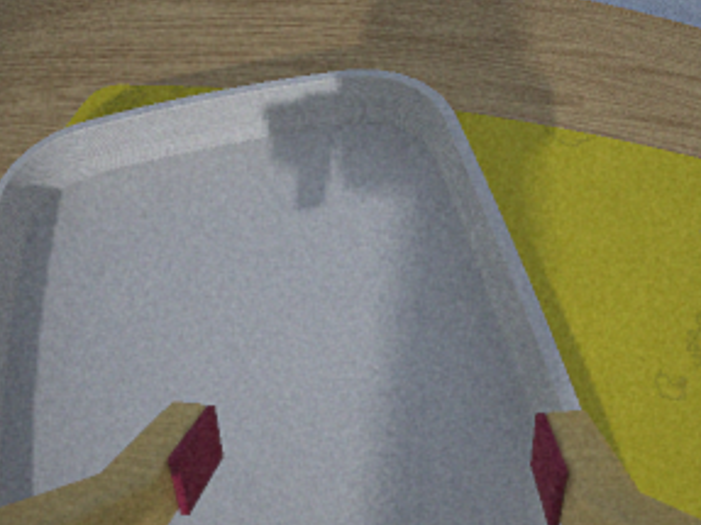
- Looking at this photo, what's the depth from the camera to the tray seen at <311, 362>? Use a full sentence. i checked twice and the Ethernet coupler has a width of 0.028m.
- The depth at the tray seen at <311, 362> is 0.179m.
